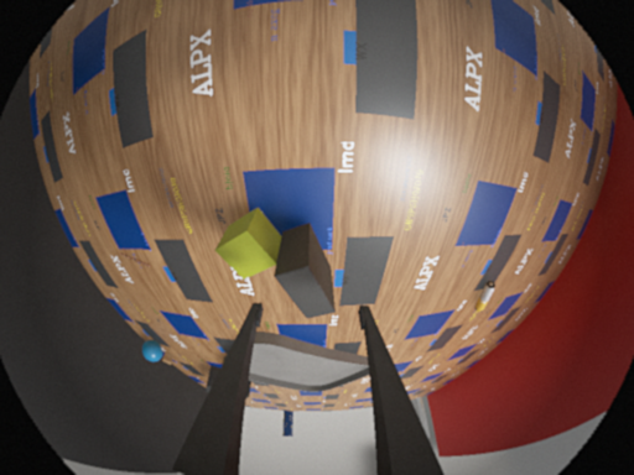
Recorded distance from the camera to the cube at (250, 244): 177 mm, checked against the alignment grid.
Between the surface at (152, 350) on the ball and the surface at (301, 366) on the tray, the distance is 411 mm.
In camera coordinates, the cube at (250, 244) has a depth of 177 mm.
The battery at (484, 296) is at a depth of 291 mm.
